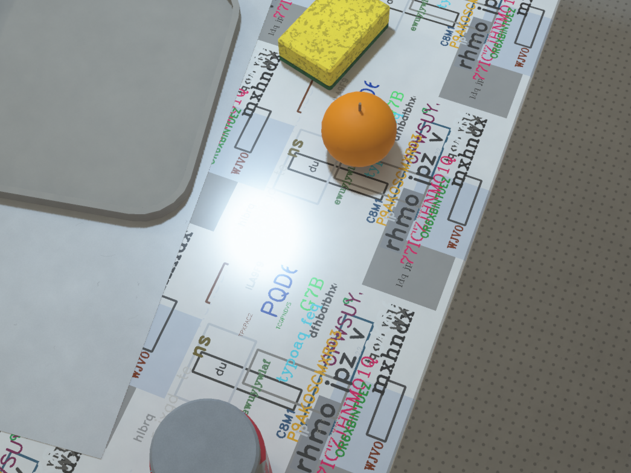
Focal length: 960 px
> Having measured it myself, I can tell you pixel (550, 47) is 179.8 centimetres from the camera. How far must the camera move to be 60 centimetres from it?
119.8 centimetres
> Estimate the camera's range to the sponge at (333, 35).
87.5 centimetres
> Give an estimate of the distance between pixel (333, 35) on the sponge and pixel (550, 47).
103 centimetres
